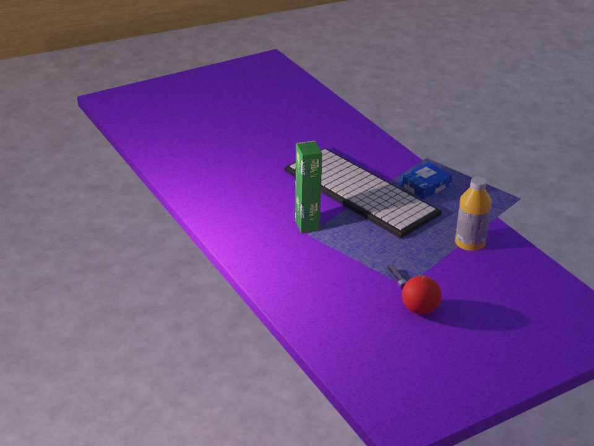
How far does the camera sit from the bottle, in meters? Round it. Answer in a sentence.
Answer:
The camera is 2 meters from the bottle.
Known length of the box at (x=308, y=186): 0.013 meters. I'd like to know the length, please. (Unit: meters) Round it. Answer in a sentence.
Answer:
Roughly 0.2 meters. The 0.013 meters figure must have the wrong number or unit.
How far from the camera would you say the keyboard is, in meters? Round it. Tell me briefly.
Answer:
2.2 meters or so.
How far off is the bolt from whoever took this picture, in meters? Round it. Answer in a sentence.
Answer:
The bolt sits about 1.9 meters away.
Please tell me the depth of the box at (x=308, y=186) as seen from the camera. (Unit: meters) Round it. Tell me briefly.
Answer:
2 meters.
